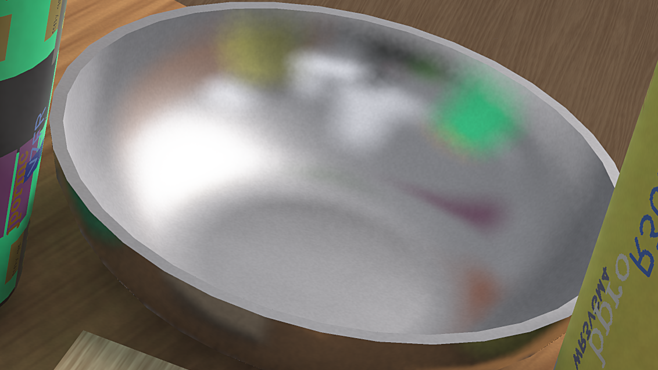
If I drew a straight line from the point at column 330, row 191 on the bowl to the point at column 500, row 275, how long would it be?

Roughly 48 millimetres

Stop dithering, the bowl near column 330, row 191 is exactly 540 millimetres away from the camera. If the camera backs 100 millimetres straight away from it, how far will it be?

640 millimetres

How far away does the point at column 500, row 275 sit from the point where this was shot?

Roughly 519 millimetres

